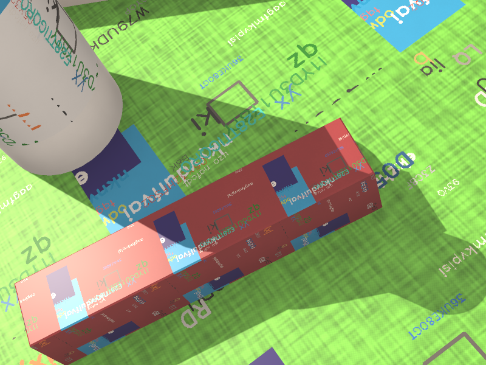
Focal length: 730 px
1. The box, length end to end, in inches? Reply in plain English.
Along its longest axis, the box measures 7.9 inches.
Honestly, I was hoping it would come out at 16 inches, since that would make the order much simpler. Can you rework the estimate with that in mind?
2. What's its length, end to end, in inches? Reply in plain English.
The span of the box along its longest direction is 7.9 inches.
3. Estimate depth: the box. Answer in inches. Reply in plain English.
The box has a depth from the camera of 15.1 inches.
